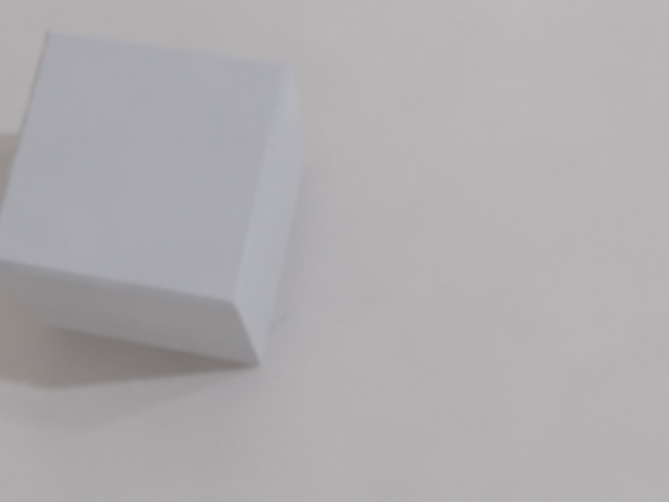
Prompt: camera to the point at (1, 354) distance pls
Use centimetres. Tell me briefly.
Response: Estimated at 25.5 cm.

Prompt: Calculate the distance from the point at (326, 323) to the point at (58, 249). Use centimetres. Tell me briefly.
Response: Roughly 6.5 cm.

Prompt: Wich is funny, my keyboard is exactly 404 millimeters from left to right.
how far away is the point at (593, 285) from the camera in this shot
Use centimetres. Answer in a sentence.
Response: I'd say 25.5 cm.

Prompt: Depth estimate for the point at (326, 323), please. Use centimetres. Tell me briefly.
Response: Depth: 25.5 cm.

